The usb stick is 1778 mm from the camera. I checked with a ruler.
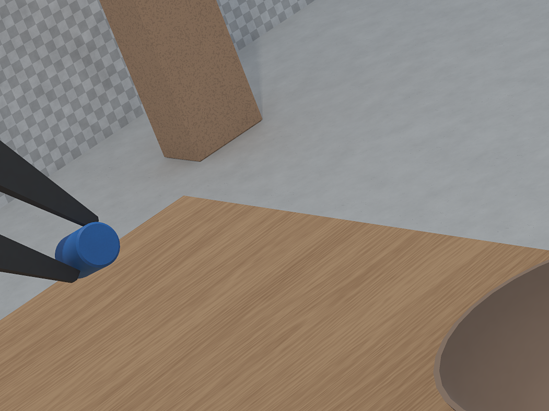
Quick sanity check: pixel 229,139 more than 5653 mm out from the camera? No.
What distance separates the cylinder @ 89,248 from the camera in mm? Around 970 mm.
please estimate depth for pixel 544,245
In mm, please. Around 3139 mm.
